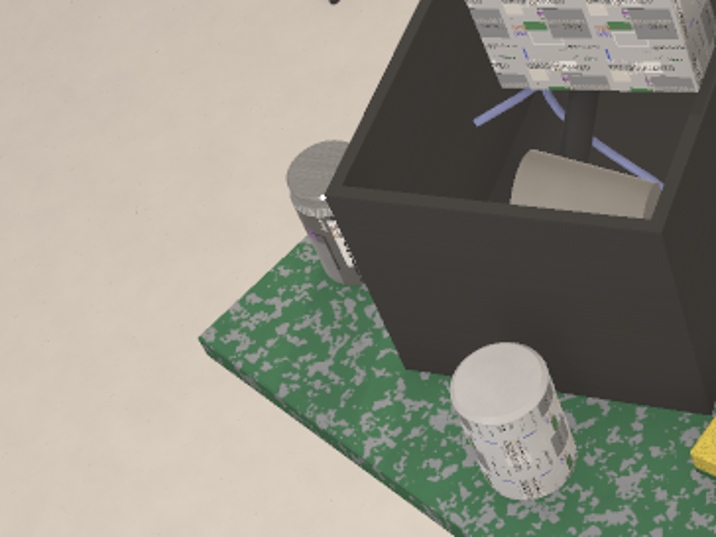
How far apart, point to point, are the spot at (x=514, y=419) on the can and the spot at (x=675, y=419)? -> about 0.5 feet
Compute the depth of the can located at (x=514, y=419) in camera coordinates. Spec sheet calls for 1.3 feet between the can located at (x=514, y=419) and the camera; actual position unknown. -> about 4.5 feet
